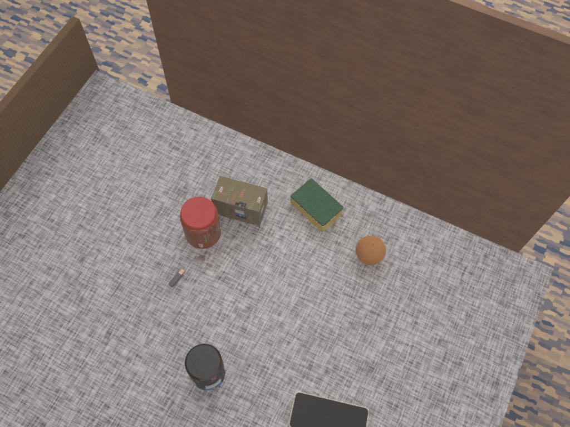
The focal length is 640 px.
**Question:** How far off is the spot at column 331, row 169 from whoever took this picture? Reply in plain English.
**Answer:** The depth at the spot at column 331, row 169 is 216cm.

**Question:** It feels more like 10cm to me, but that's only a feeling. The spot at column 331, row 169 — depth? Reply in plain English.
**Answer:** The distance from the camera to the spot at column 331, row 169 is 216cm.

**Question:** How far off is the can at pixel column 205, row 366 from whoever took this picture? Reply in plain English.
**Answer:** The depth at the can at pixel column 205, row 366 is 126cm.

